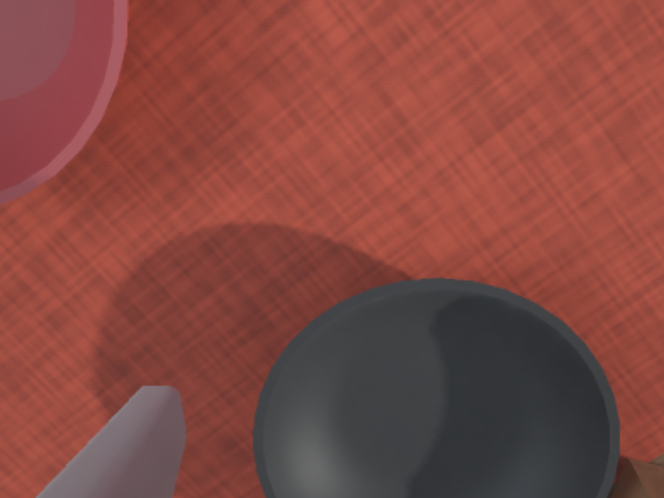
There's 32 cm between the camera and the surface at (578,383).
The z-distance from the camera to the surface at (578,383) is 32 cm.
